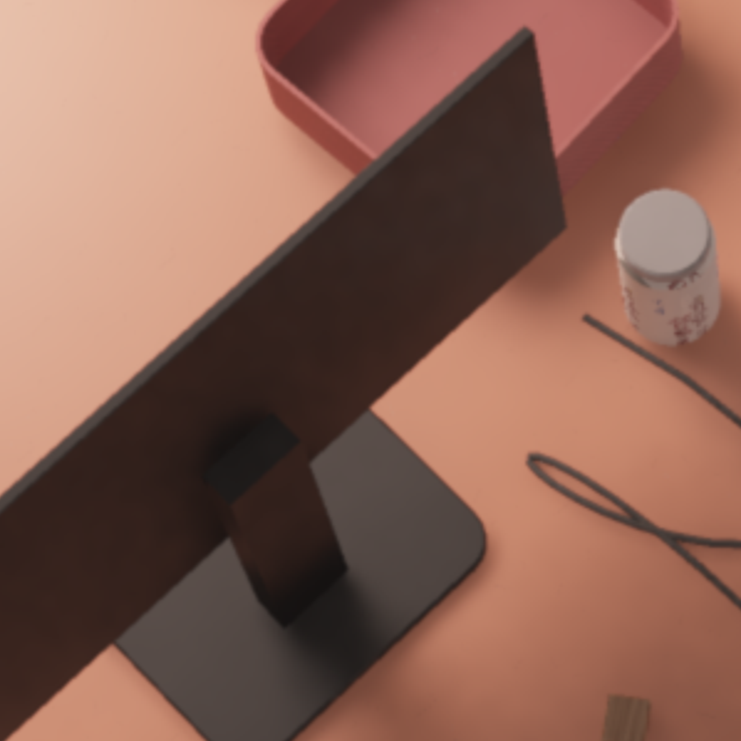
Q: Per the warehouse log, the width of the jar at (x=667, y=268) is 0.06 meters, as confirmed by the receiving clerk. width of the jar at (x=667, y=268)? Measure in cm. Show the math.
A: Real span = 6.0 cm, as given
Answer: 6.0 cm
